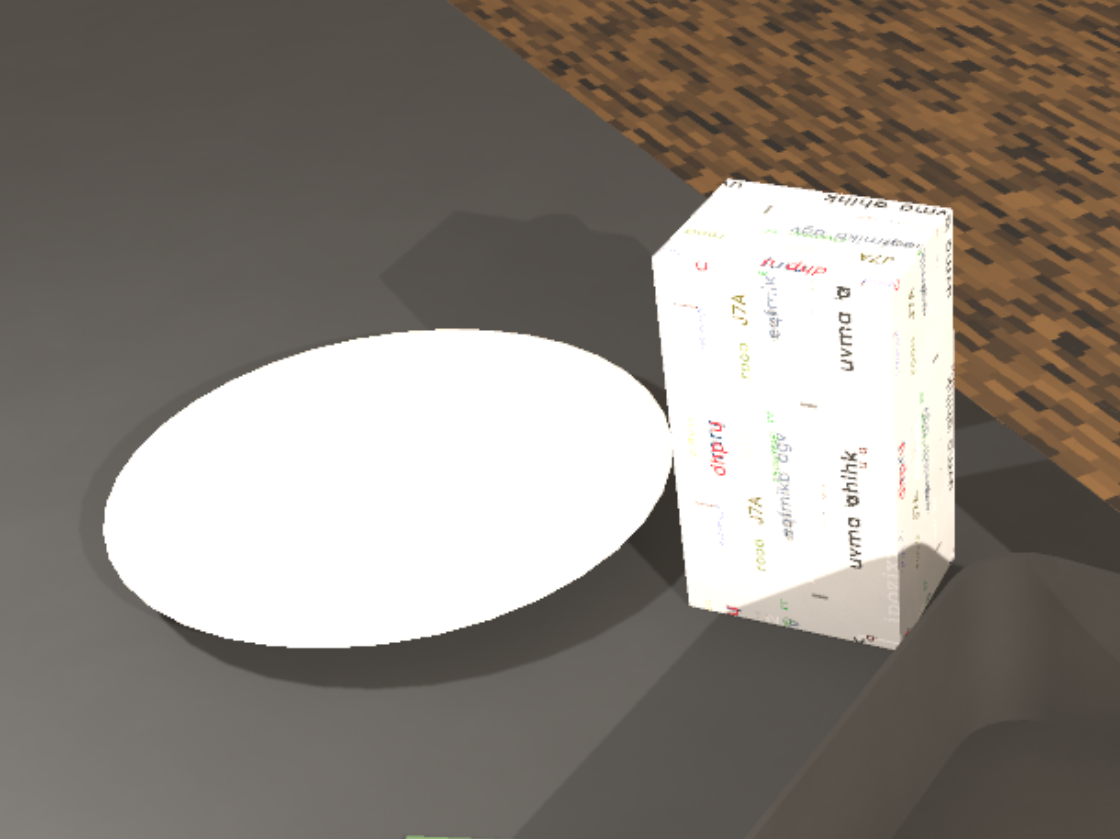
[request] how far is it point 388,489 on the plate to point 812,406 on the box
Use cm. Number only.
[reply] 24.9
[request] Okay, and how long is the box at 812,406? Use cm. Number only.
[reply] 17.4
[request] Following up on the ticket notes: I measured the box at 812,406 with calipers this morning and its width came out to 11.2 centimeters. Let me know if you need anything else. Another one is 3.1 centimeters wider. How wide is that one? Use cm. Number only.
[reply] 14.3
